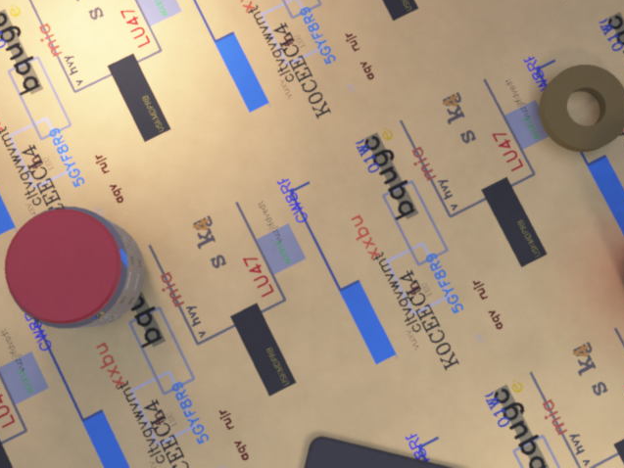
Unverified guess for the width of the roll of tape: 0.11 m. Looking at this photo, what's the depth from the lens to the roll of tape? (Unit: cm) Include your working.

True span ≈ 7.4 cm
Edges: (543, 128), (623, 88)
Apparent span = √((623 − 543)² + (128 − 88)²) = 89 px
Focal length ≈ 1230 px
Depth = focal length × true span / apparent span = 1230 × 7.4 / 89 = 102.3 cm
